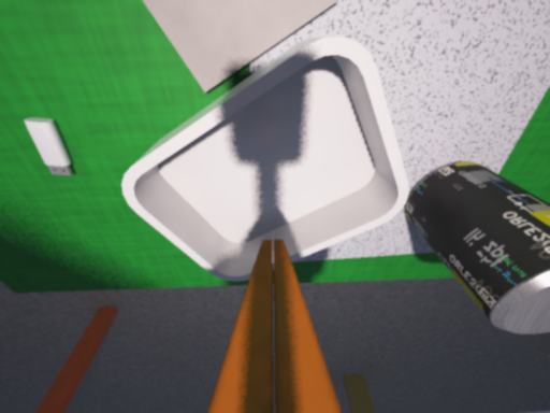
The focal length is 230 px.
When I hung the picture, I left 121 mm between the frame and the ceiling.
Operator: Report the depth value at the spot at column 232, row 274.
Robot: 205 mm
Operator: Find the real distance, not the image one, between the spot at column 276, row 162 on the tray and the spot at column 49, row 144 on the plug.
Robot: 166 mm
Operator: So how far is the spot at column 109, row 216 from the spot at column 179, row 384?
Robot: 2776 mm
